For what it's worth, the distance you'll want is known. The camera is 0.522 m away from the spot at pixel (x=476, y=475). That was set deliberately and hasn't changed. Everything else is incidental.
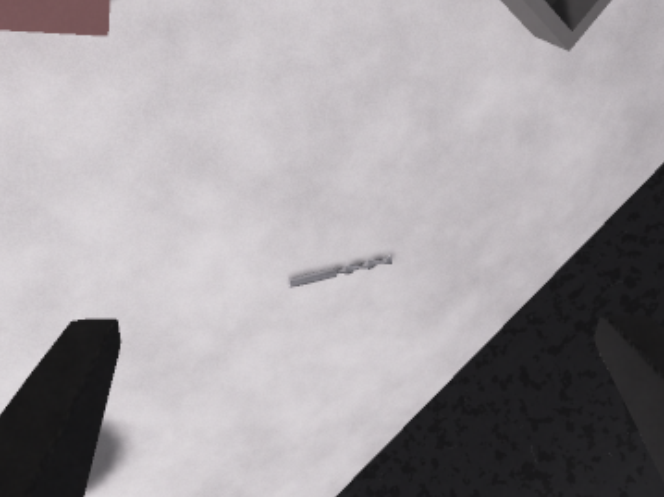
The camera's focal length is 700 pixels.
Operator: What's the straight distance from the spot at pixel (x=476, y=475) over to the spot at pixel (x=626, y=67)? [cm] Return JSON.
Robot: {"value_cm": 30.9}
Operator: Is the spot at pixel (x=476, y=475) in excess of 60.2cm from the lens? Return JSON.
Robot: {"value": false}
